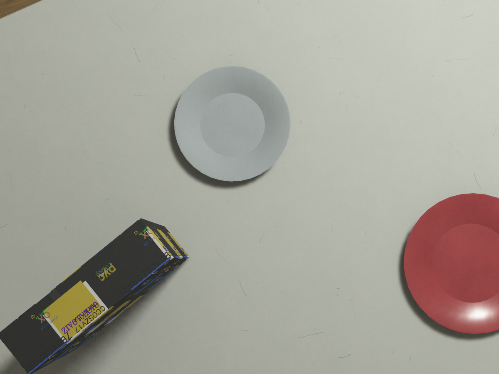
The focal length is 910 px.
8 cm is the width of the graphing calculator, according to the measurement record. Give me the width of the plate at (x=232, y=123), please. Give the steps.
Depth ~ 126.4 cm
Opposite edges: (180, 97), (283, 149)
Span in pixels = sqrt((283 - 180)**2 + (149 - 97)**2) = 115 px
Real span = depth * span in pixels / focal length = 126.4 * 115 / 910 = 16.0 cm
